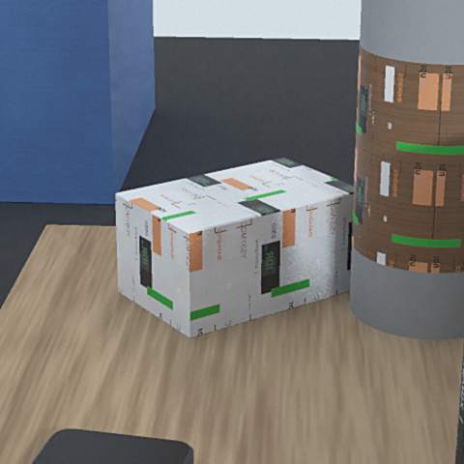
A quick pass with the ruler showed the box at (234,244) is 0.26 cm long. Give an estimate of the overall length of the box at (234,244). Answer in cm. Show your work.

0.26 cm can't be right, so I'll go by the picture.
Depth ≈ 76.2 cm
Edges: (118, 273), (351, 223)
Span in the image = √((351 - 118)² + (273 - 223)²) = 238 px
Focal length ≈ 1300 px
Real span = depth × span in the image / focal length = 76.2 × 238 / 1300 = 14.0 cm
